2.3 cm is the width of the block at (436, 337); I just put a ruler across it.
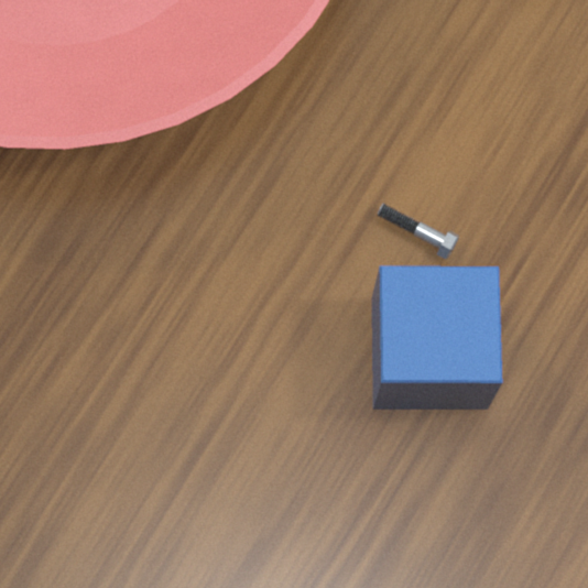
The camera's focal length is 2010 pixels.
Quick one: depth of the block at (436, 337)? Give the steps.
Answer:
True size ≈ 2.3 cm, as given
Opposite edges: (372, 337), (500, 337)
Size in pixels = 500 − 372 = 128 px
Depth = focal length × true size ÷ size in pixels = 2010 × 2.3 ÷ 128 = 36.1 cm
